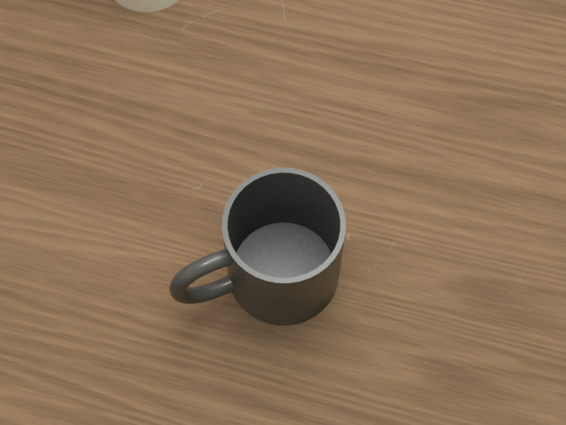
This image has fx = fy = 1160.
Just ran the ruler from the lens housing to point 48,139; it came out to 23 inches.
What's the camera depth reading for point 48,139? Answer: 23 inches
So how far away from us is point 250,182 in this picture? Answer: 20 inches
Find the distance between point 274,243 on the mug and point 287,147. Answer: 2 inches
